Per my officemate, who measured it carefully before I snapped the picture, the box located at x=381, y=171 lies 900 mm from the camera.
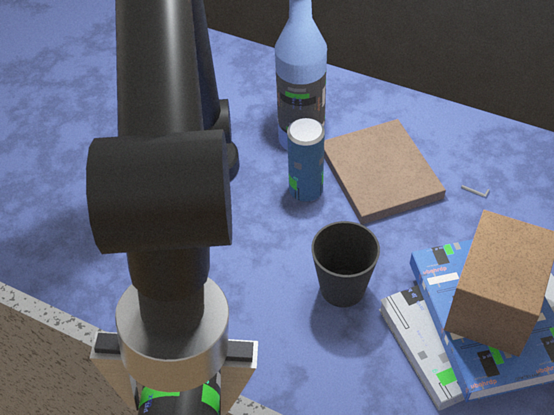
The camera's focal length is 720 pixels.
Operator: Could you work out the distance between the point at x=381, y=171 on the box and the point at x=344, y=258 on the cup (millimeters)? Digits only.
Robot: 143
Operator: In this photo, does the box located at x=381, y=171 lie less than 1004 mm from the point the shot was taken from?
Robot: yes
